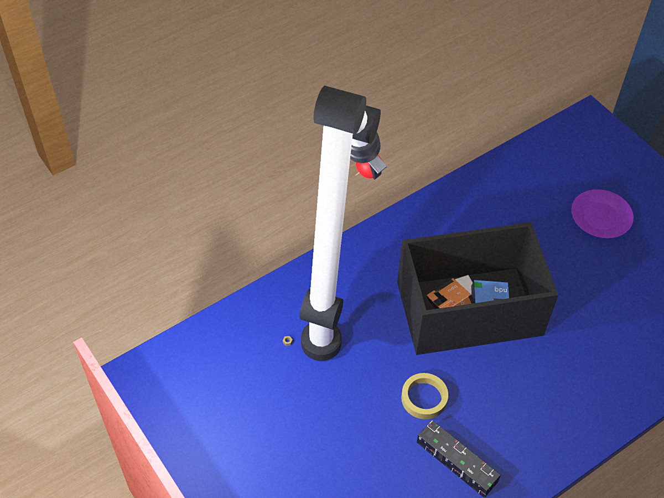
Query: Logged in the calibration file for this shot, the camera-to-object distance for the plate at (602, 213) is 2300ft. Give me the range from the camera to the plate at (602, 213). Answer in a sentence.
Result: Roughly 8.3ft. The 2300ft figure must have the wrong number or unit.
